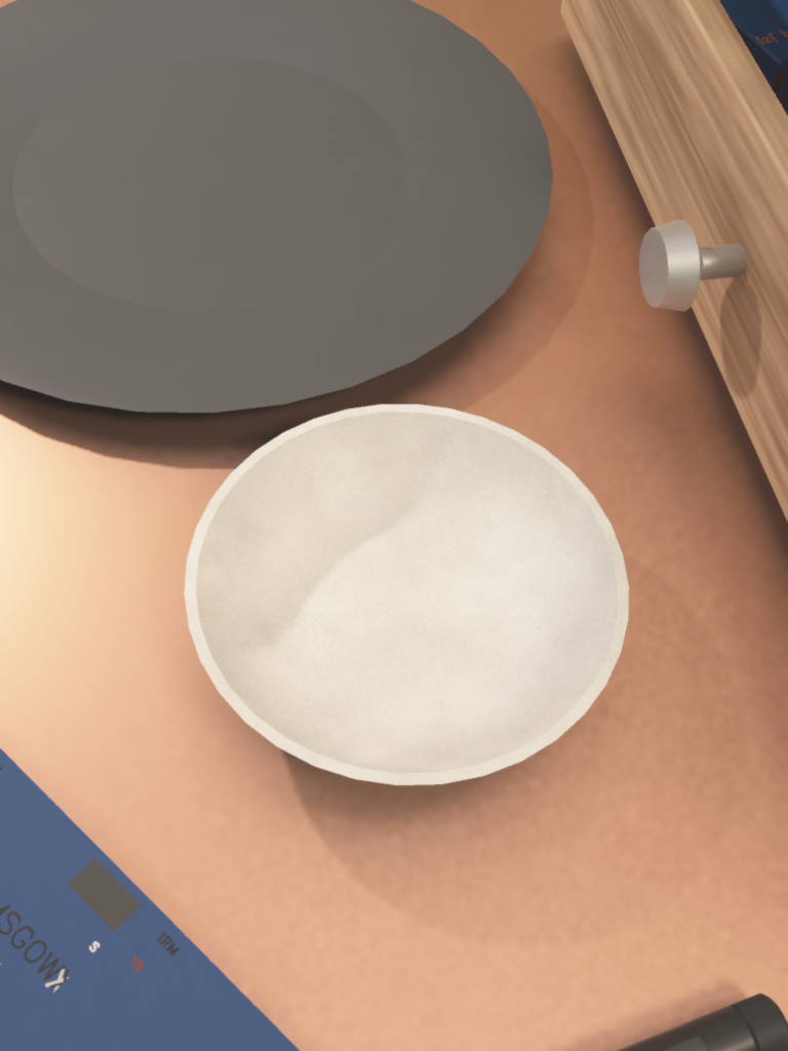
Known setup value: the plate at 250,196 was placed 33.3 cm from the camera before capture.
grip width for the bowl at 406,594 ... 9.4 cm.
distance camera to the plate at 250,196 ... 33.3 cm.
